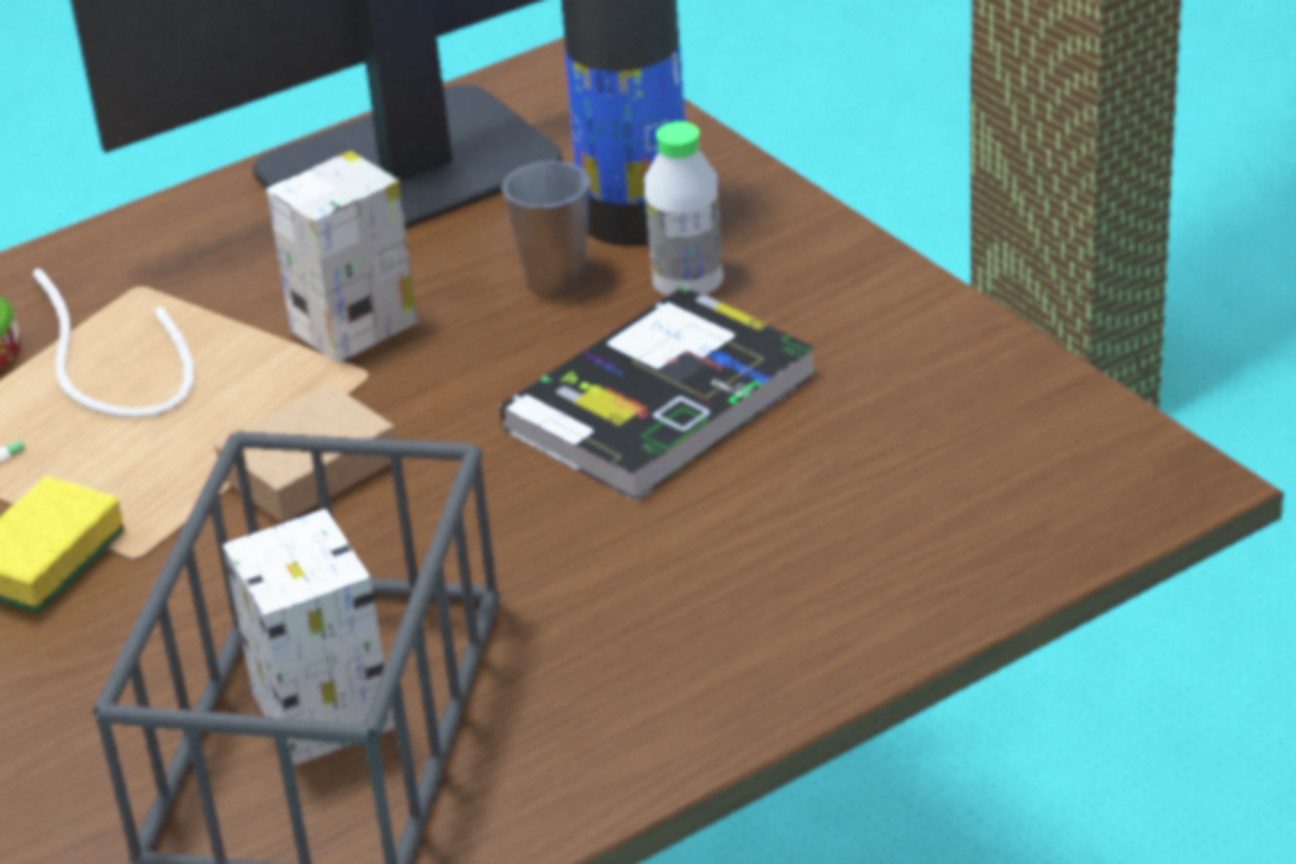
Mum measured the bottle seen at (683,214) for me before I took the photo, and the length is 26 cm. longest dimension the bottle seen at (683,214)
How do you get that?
True span = 26.0 cm (your figure)
There's nothing to calculate: the length is 26.0 cm.
